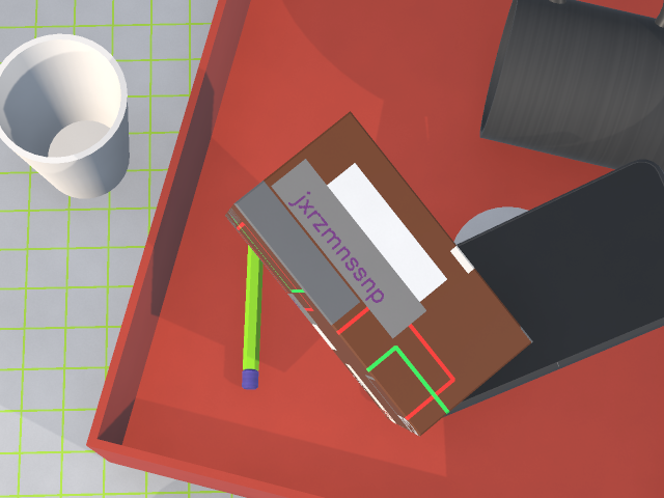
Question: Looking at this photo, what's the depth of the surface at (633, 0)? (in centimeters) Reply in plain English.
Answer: The camera is separated from the surface at (633, 0) by 69.8 cm.

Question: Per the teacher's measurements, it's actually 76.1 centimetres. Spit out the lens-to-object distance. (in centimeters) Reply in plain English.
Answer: The distance between the lens and the surface at (633, 0) is 76.1 cm.

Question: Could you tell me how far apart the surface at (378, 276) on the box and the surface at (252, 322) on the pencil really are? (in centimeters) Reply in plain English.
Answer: The direct distance between the surface at (378, 276) on the box and the surface at (252, 322) on the pencil works out to 14.1 cm.

